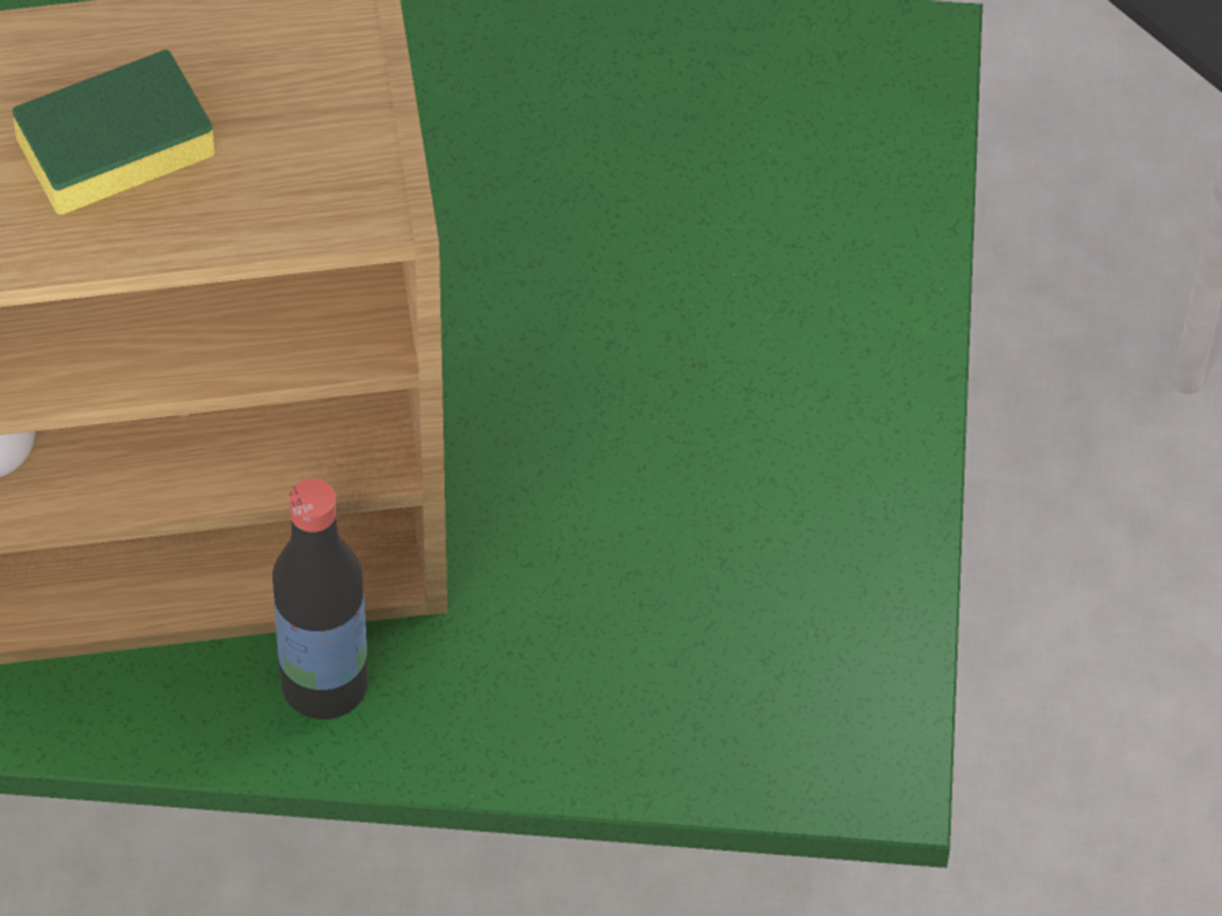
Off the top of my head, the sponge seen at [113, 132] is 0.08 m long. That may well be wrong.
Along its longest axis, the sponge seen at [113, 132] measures 0.11 m.
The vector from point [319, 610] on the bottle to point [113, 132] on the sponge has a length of 0.37 m.
